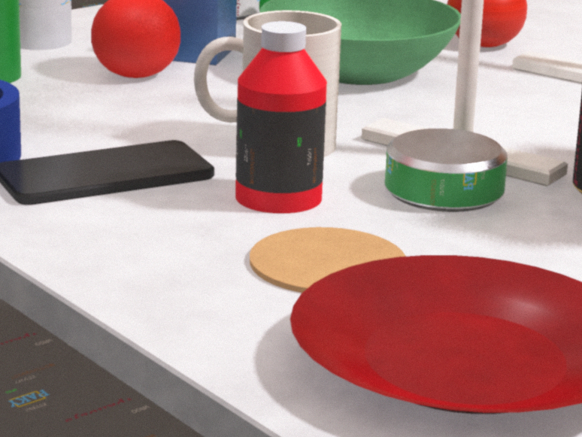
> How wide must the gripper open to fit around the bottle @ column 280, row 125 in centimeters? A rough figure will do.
6cm
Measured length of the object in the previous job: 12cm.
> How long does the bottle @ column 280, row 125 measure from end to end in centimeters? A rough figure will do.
13cm
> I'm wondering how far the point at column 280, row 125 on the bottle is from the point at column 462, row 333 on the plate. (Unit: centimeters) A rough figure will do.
22cm
